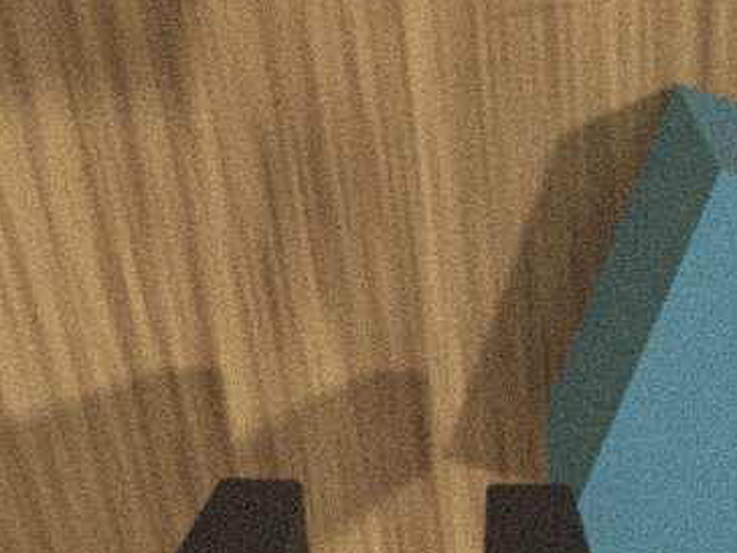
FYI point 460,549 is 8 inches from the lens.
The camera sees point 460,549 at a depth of 8 inches.
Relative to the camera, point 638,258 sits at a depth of 6 inches.
